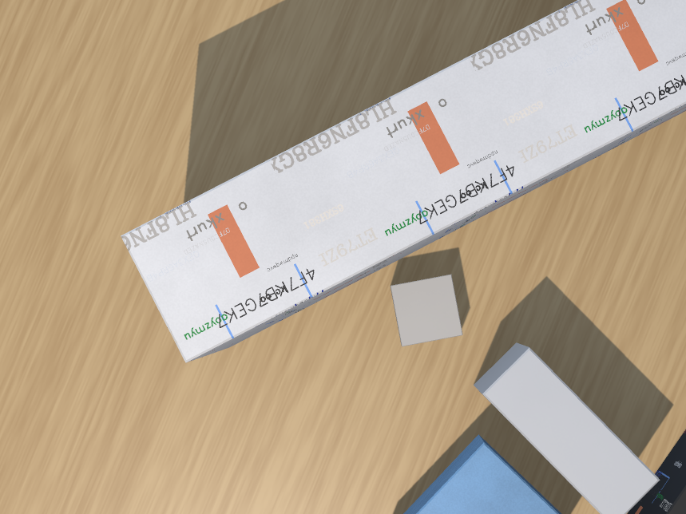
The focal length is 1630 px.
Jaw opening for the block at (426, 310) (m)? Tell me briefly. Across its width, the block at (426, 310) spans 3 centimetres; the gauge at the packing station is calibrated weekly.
0.03 m

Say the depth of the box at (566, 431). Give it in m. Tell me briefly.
Depth: 0.758 m.

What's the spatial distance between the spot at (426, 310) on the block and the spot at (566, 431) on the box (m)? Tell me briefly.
It comes to 0.096 m.

